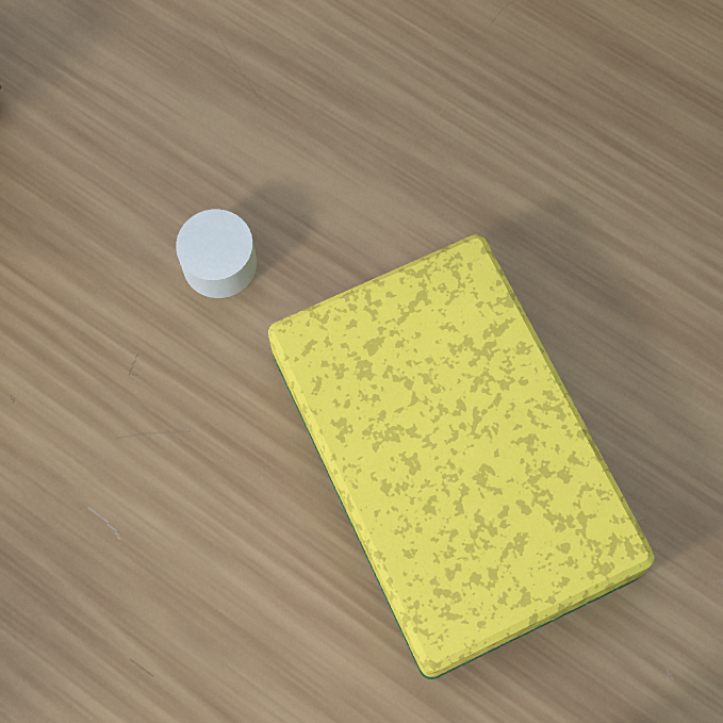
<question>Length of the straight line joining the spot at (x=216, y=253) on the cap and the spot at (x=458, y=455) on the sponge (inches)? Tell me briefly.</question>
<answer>About 3.9 inches apart.</answer>
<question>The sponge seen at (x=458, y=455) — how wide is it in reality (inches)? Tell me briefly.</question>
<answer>I'd put it at 2.9 inches.</answer>
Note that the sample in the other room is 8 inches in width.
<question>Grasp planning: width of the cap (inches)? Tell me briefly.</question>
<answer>0.9 inches, roughly.</answer>
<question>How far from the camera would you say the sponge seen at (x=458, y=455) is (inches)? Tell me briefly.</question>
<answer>It's roughly 17.5 inches from the lens.</answer>
